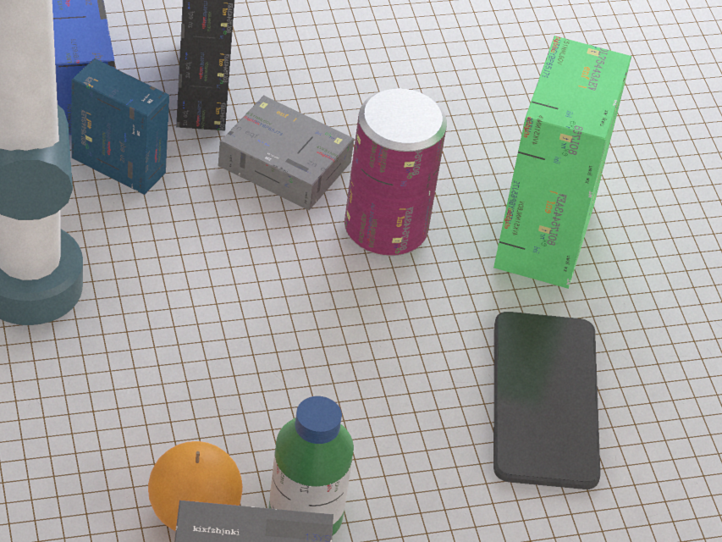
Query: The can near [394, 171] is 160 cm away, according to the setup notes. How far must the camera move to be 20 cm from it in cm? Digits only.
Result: 140
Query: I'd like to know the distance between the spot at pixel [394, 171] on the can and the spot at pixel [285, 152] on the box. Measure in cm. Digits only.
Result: 13
